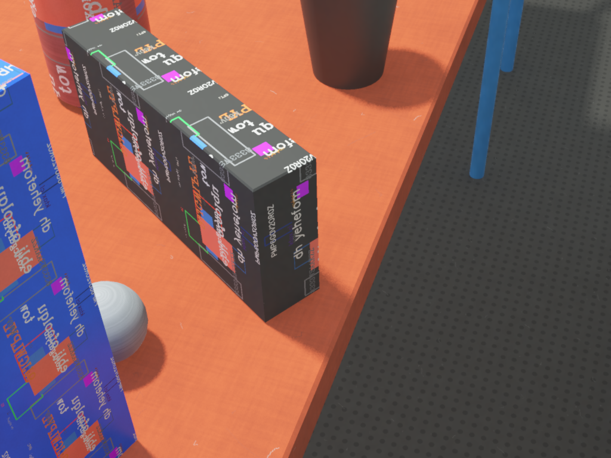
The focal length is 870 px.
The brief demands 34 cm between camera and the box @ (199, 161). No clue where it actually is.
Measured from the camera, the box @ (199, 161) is 41 cm away.
